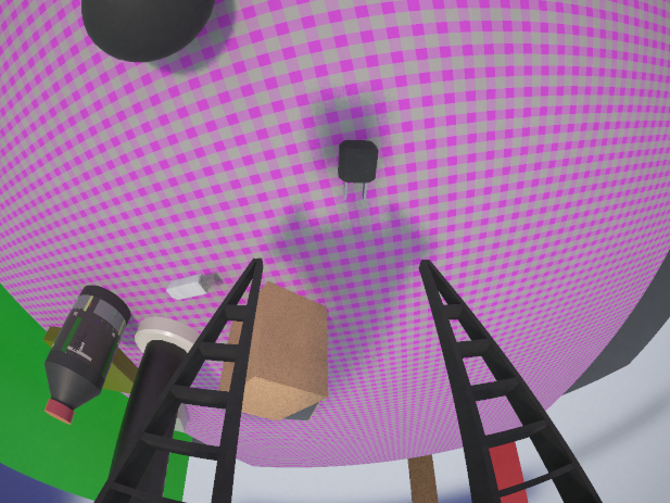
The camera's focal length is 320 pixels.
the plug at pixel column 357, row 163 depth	18.1 cm
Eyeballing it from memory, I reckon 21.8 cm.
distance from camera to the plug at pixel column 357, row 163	18.1 cm
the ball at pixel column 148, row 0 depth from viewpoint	7.8 cm
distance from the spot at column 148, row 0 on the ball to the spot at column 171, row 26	1.7 cm
